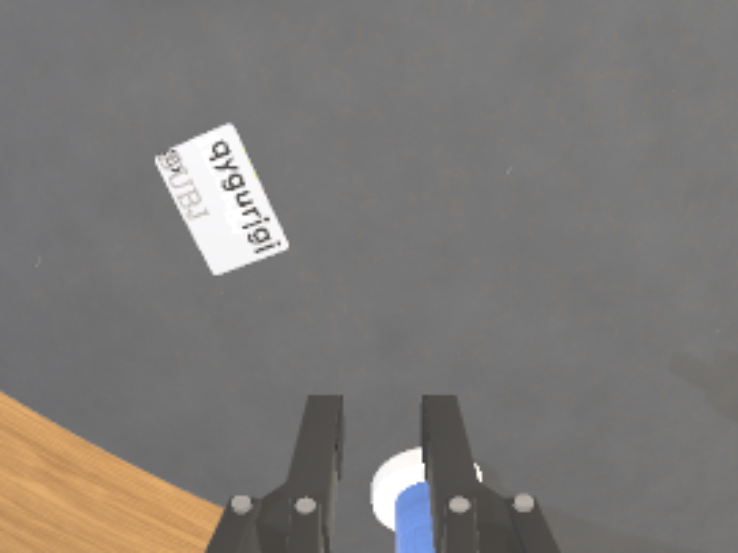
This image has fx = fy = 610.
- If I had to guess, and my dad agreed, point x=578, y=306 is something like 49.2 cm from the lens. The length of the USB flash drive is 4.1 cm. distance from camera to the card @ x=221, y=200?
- 35.6 cm
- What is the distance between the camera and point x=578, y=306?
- 39.8 cm
